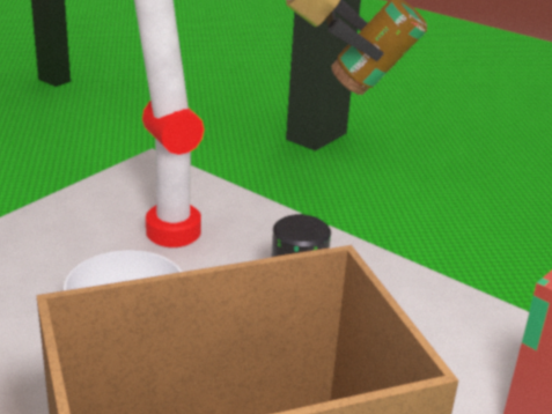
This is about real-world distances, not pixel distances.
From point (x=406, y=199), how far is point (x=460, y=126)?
Just about 78 cm.
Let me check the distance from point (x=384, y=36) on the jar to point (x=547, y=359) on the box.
That's roughly 56 cm.
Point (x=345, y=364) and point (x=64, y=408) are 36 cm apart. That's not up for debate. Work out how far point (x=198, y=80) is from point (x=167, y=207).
Straight line: 332 cm.
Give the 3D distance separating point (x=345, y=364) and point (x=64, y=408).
The stated value is 36 cm.
